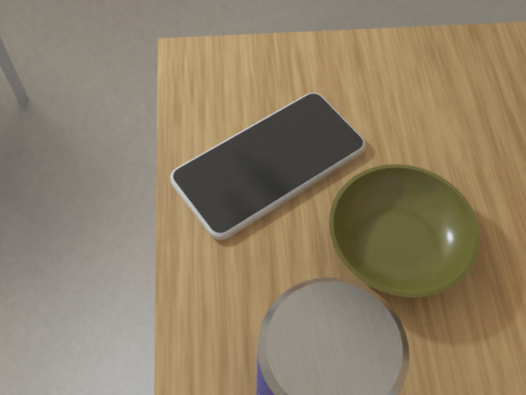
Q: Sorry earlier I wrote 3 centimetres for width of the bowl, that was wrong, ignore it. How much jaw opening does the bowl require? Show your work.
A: Depth: about 44.1 cm
Opposite edges: (331, 208), (478, 253)
Span in the image = sqrt((478 - 331)^2 + (253 - 208)^2) = 154 px
Focal length: about 650 px
True span = depth * span in the image / focal length = 44.1 * 154 / 650 = 10.4 cm
